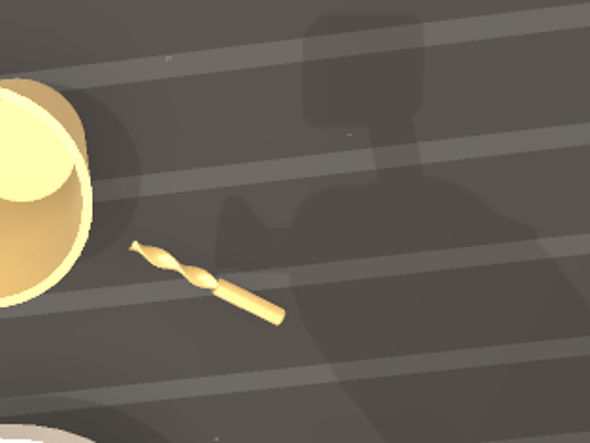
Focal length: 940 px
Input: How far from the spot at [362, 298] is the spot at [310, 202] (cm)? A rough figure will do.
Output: around 5 cm
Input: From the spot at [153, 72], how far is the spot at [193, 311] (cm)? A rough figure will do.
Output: around 10 cm
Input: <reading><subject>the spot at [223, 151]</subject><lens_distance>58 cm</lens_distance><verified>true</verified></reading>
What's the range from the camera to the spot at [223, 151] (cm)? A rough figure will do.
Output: 58 cm
